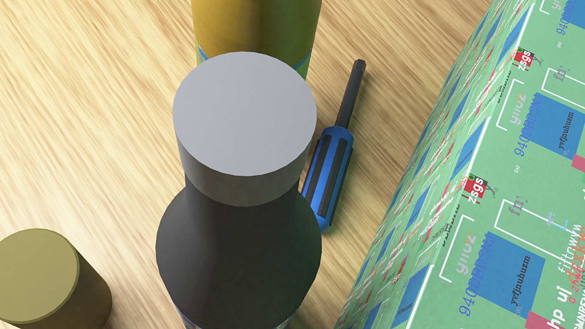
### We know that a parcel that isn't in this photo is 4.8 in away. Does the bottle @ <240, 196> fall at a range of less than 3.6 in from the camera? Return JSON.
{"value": false}

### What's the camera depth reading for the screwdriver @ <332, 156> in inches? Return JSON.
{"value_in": 13.6}

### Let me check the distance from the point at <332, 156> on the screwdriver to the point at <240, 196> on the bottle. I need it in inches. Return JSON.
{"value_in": 9.1}

